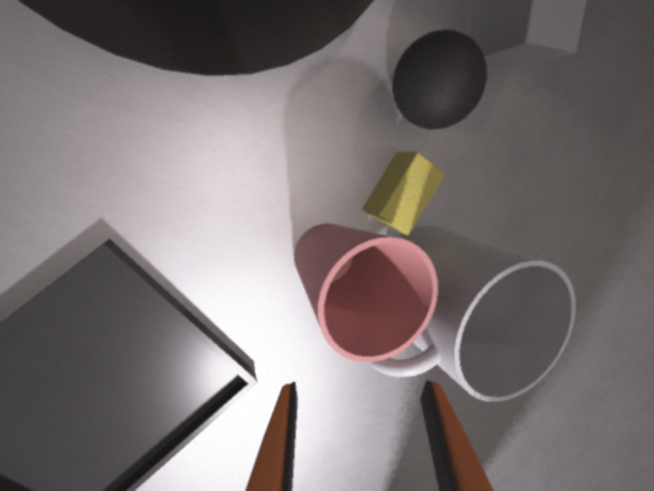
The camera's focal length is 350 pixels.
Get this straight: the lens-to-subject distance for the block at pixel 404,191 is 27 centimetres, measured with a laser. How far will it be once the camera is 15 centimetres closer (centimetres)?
That would be 12 centimetres.
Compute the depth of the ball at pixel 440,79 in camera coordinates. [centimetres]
That's 23 centimetres.
